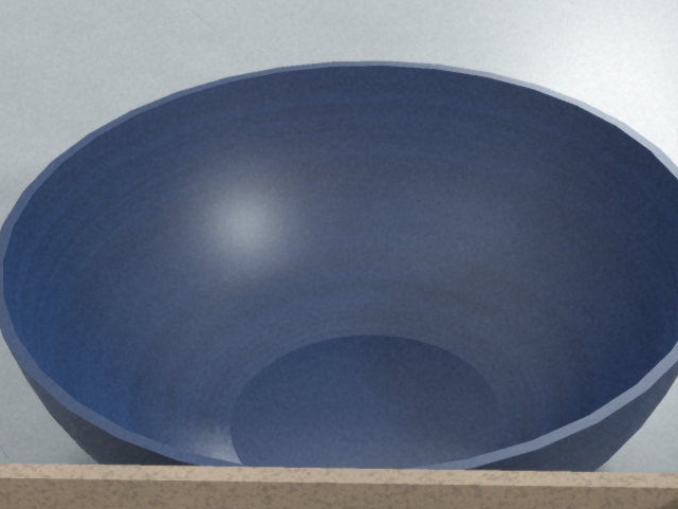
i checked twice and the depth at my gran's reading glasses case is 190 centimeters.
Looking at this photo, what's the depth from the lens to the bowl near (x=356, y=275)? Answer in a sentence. Seen from the camera, the bowl near (x=356, y=275) lies at a depth of 50 centimeters.
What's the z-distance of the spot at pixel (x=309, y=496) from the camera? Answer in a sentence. The spot at pixel (x=309, y=496) sits 34 centimeters from the camera.
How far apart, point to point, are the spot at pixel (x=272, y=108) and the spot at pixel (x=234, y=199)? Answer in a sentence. Between the spot at pixel (x=272, y=108) and the spot at pixel (x=234, y=199), the distance is 3 centimeters.
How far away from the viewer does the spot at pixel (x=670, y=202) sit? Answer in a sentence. The camera is separated from the spot at pixel (x=670, y=202) by 45 centimeters.
